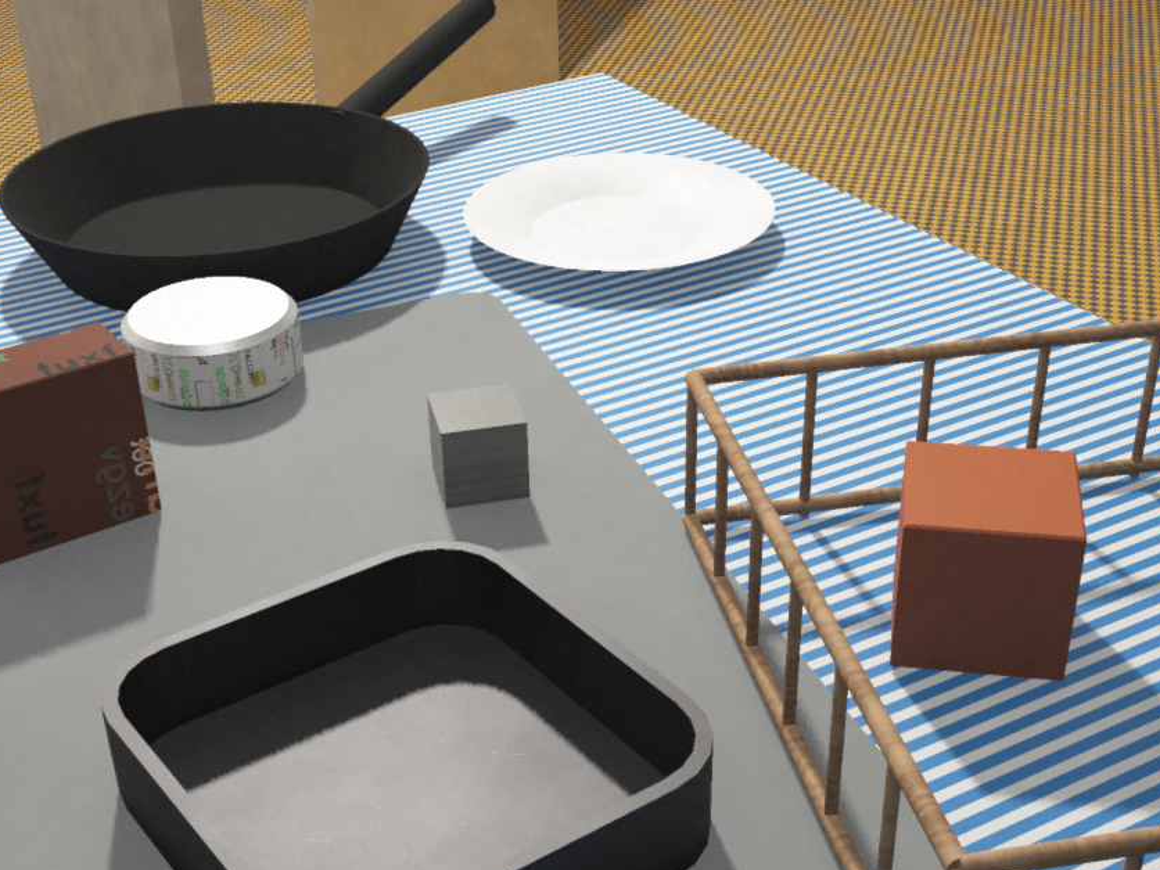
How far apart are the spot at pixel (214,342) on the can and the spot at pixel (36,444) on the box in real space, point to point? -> Estimated: 5.1 in.
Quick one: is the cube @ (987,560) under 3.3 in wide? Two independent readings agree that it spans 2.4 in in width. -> yes
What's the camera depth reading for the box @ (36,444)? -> 26.3 in from the camera.
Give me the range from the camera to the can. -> It's 30.3 in away.
